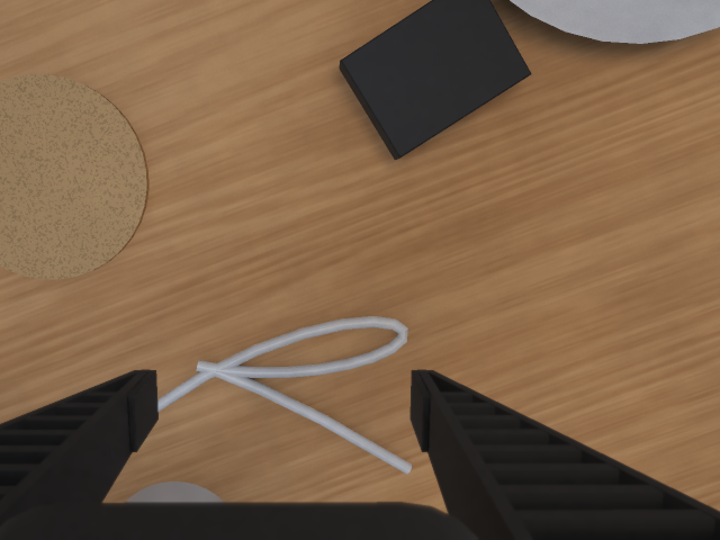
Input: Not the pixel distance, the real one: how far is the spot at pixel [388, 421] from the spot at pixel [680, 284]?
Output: 17.2 cm
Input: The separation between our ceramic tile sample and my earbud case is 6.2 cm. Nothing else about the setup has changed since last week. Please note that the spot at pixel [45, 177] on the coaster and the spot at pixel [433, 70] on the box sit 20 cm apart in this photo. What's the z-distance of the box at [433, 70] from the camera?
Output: 28.6 cm
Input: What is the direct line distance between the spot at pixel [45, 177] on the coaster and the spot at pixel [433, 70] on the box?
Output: 20 cm
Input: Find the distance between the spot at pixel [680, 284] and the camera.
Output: 33 cm
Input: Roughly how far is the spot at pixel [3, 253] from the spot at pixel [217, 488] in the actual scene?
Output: 16.9 cm
